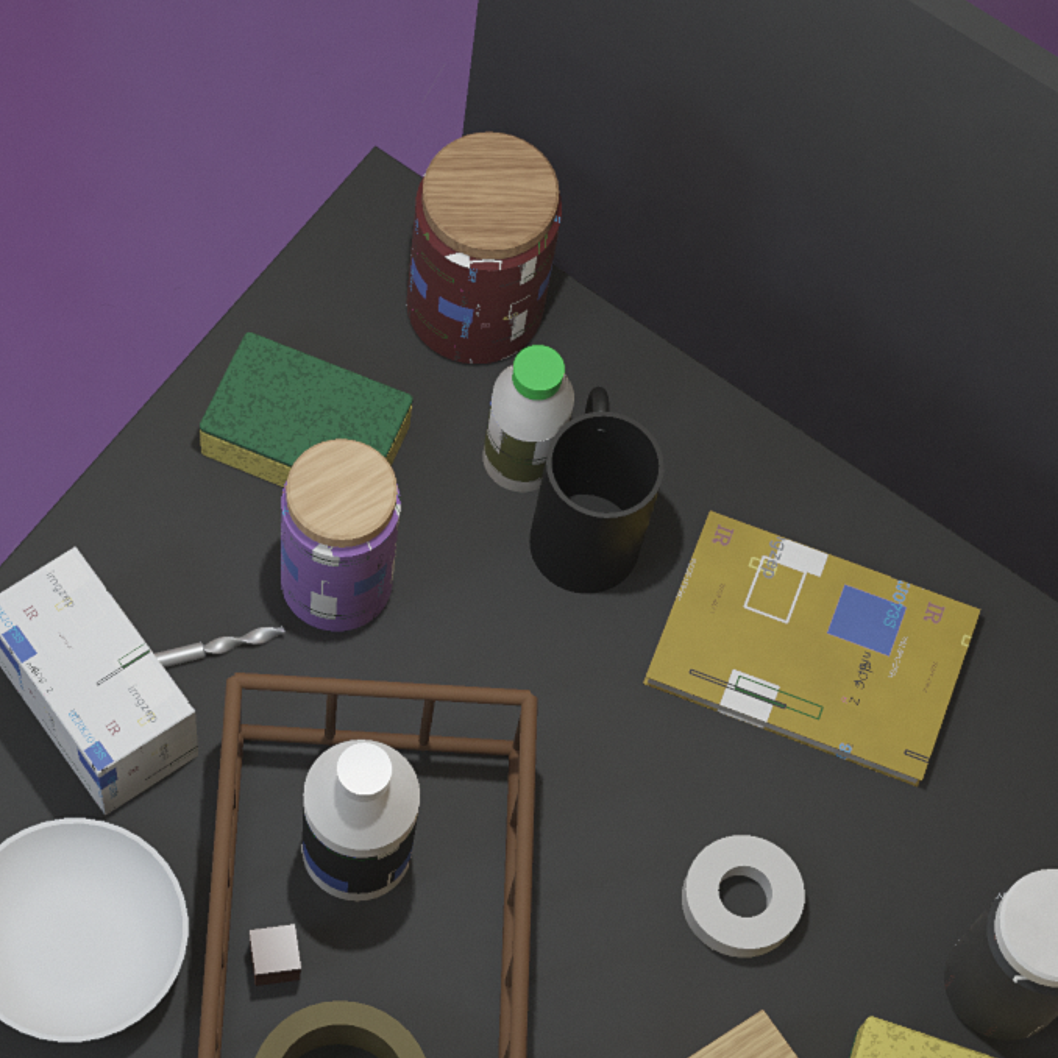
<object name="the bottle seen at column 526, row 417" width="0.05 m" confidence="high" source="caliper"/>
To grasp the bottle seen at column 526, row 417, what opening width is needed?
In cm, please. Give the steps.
True span ≈ 5.0 cm, as given
So the width is 5.0 cm.
